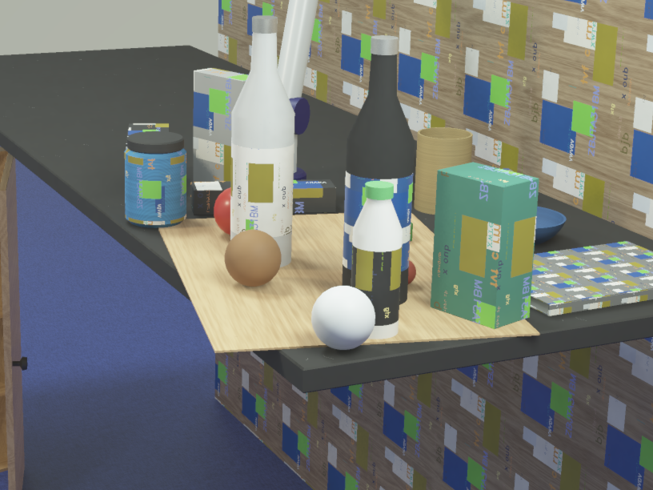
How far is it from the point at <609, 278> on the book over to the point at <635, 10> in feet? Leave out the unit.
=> 1.6
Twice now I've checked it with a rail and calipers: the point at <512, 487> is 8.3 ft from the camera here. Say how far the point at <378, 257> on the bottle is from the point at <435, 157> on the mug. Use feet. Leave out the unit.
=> 1.7
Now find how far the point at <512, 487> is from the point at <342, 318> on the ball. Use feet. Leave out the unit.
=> 3.6
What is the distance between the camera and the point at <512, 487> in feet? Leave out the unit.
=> 8.3
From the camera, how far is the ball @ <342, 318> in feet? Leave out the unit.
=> 5
